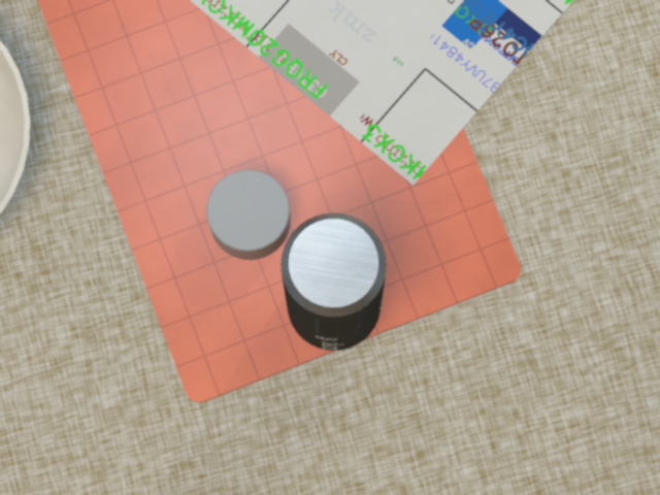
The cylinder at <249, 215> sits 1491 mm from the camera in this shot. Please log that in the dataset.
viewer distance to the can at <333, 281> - 1336 mm
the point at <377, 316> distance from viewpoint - 1474 mm
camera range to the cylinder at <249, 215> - 1491 mm
